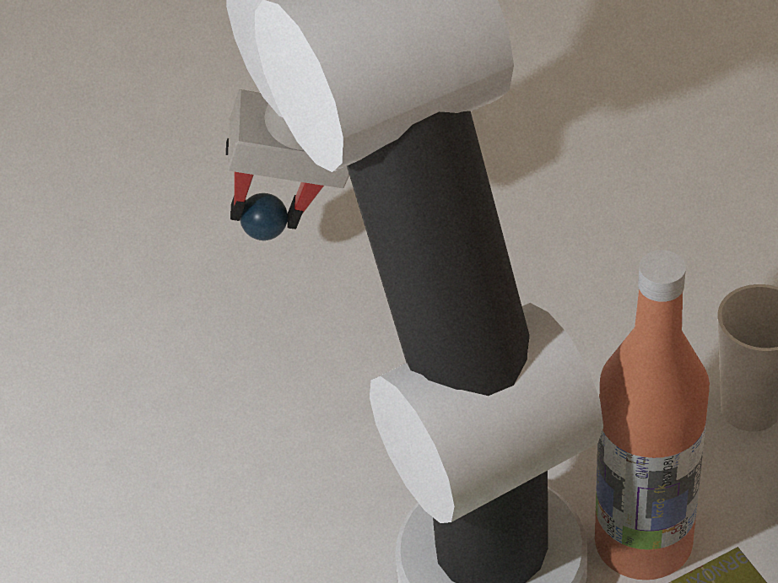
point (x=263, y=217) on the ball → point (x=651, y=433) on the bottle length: 0.42 m
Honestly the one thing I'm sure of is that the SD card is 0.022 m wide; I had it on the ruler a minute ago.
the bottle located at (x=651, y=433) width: 0.072 m
